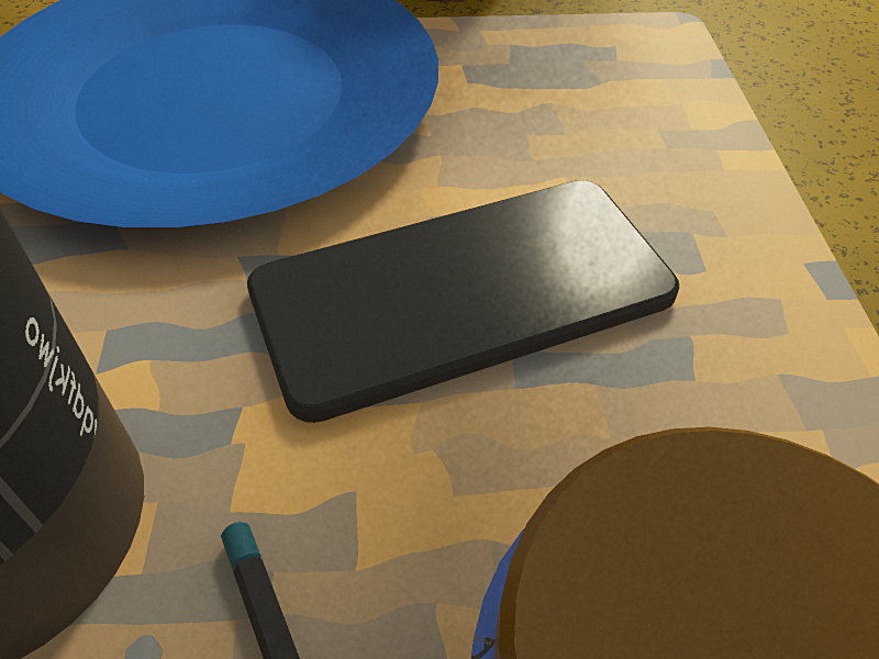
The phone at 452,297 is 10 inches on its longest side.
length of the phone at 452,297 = 10 inches
